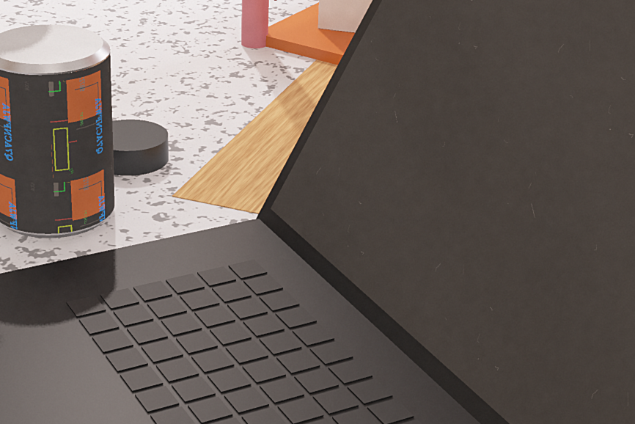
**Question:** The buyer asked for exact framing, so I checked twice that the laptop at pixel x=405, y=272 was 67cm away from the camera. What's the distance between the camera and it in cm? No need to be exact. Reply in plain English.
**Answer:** It's 67cm.

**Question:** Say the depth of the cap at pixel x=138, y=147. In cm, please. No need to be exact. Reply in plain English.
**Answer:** The camera is 83cm from the cap at pixel x=138, y=147.

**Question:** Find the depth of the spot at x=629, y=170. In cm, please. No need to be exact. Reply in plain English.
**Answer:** Depth: 59cm.

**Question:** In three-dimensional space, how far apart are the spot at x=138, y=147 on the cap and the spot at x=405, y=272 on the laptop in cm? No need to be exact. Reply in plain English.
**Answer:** I get 23cm.

